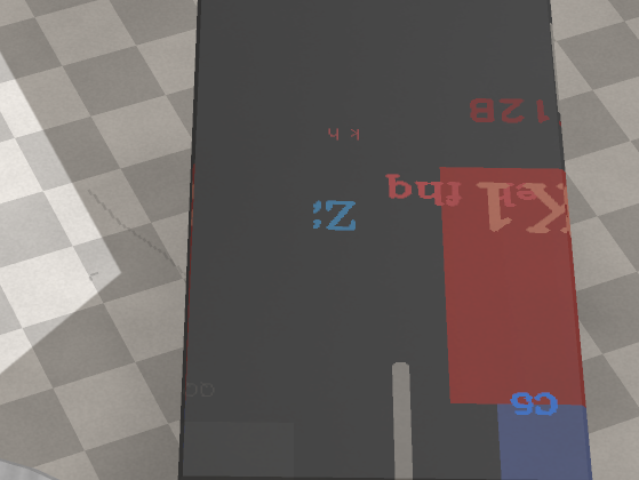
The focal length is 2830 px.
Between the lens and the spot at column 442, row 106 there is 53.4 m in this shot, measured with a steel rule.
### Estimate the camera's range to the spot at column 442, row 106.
That 53.4 m doesn't fit this picture. I'd estimate 53.4 cm.

